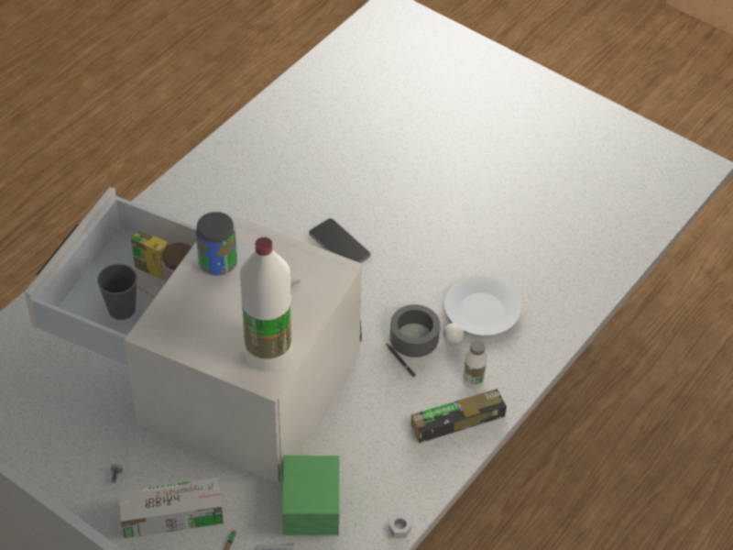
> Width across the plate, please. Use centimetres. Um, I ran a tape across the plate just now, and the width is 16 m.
That 16 m doesn't fit this picture. I'd estimate 16 cm.
